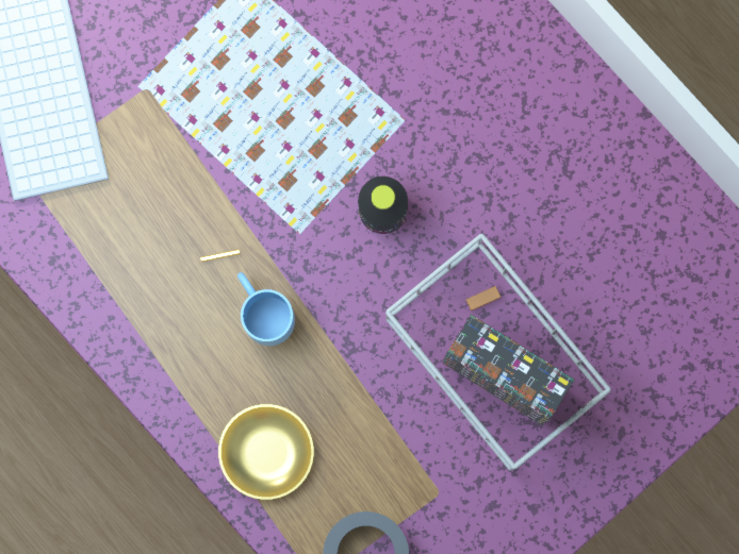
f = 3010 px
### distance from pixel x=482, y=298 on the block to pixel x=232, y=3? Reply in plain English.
A string stretched from pixel x=482, y=298 on the block to pixel x=232, y=3 would measure 0.52 m.

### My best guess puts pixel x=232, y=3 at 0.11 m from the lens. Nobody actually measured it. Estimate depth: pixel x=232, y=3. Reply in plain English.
The depth of pixel x=232, y=3 is 4.06 m.

